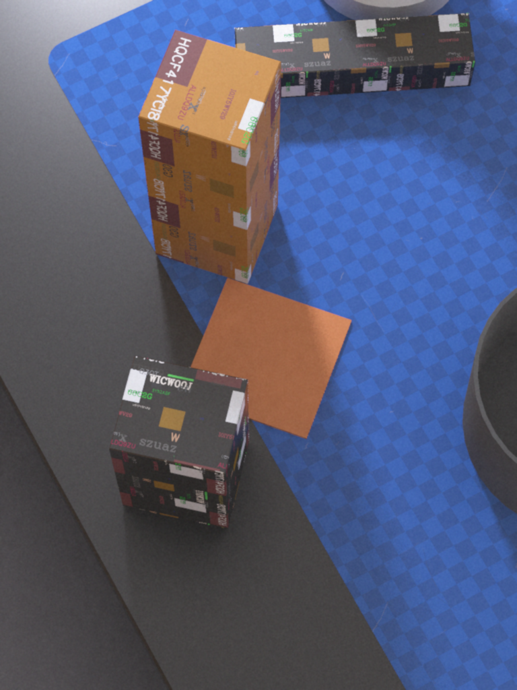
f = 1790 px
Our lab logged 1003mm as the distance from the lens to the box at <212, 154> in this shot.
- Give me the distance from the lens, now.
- Using the given value, 1003mm.
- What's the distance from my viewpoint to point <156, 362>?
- The depth is 1015mm.
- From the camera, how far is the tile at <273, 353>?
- The depth is 1134mm.
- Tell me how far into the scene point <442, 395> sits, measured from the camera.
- Depth: 1126mm.
